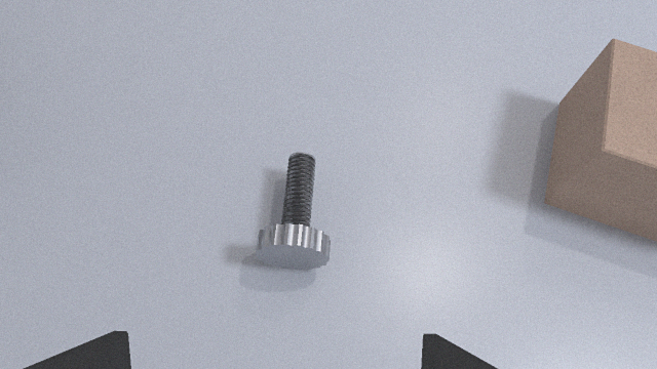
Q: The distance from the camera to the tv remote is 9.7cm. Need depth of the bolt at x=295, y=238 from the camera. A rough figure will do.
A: Around 20cm.
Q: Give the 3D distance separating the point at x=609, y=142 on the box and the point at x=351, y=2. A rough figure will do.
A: 15cm
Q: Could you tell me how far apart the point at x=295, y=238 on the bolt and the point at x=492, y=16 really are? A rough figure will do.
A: It's about 19cm.
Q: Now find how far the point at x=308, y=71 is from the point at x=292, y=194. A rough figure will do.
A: That's roughly 8cm.
